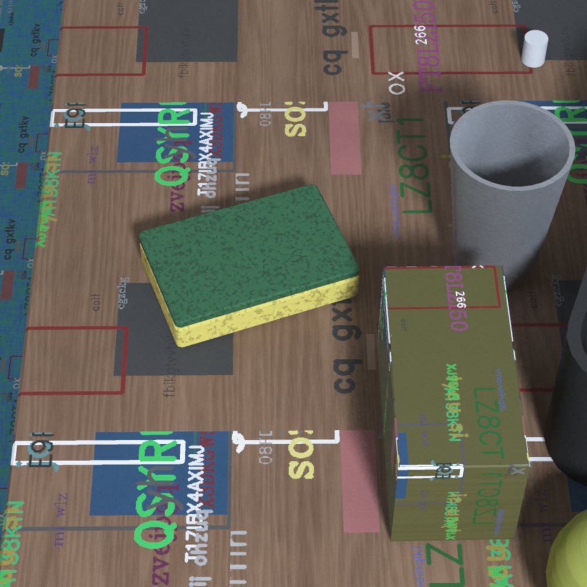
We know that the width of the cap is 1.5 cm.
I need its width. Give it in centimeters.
1.5
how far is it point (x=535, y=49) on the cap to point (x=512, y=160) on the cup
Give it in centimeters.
14.8
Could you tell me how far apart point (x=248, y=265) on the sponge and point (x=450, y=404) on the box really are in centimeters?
16.9
